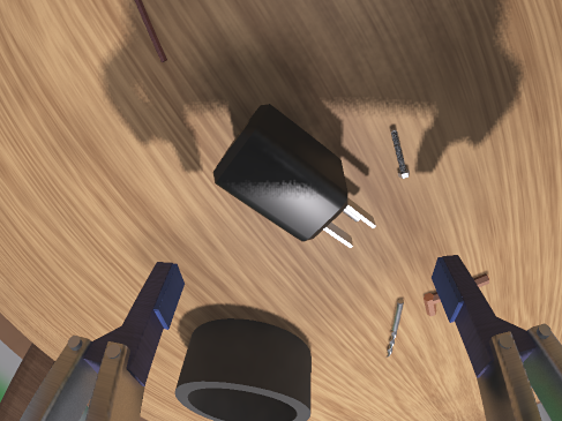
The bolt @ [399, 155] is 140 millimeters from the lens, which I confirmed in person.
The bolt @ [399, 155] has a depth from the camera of 140 millimeters.
